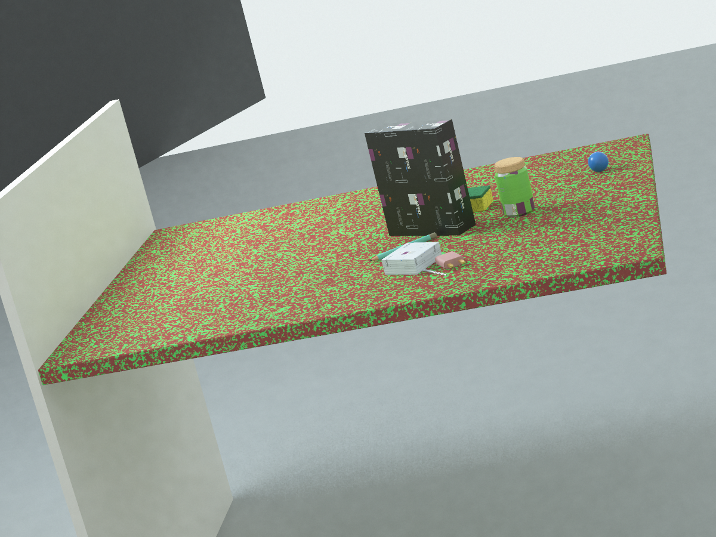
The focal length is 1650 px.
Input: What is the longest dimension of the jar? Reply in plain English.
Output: Probably 0.11 metres.
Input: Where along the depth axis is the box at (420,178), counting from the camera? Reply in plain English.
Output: 3.06 metres or so.
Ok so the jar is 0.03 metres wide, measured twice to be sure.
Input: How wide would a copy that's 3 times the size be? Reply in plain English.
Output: Going by the figure you gave, it's 0.09 metres.
